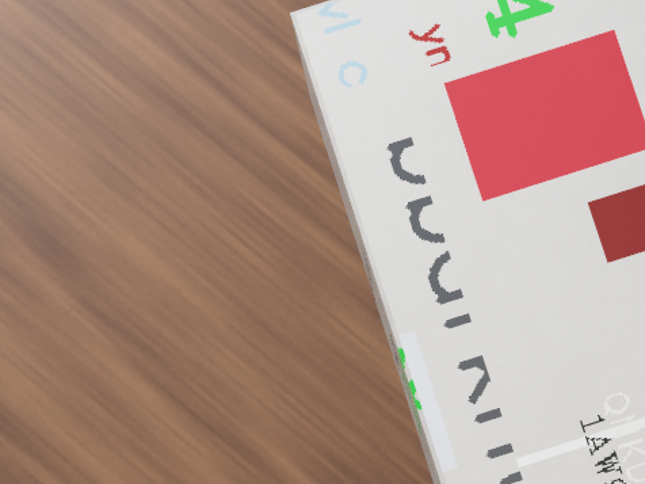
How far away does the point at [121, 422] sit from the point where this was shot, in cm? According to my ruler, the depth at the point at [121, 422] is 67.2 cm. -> 67.2 cm.
